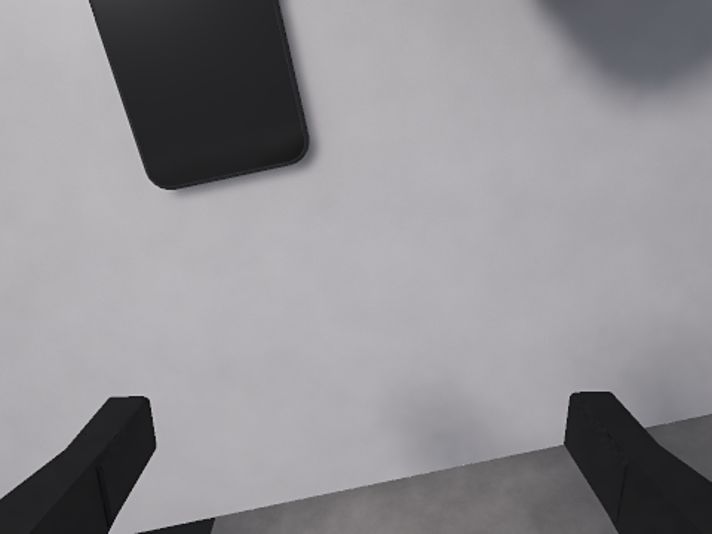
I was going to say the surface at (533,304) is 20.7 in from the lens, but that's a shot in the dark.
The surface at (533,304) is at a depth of 10.5 in.
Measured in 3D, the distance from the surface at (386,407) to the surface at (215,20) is 8.3 in.
